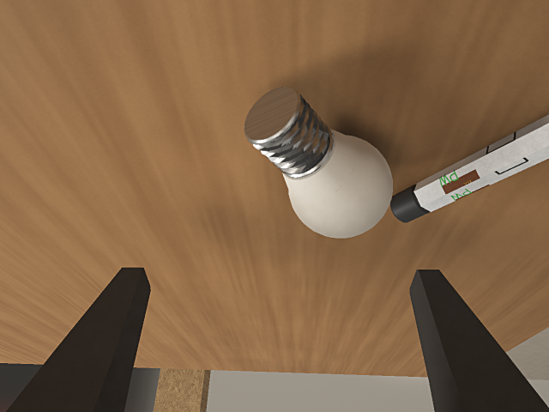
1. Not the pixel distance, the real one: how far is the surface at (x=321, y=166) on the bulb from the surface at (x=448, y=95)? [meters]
0.041 metres
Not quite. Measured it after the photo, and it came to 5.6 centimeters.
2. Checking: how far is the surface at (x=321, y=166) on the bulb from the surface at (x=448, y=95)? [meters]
0.056 metres
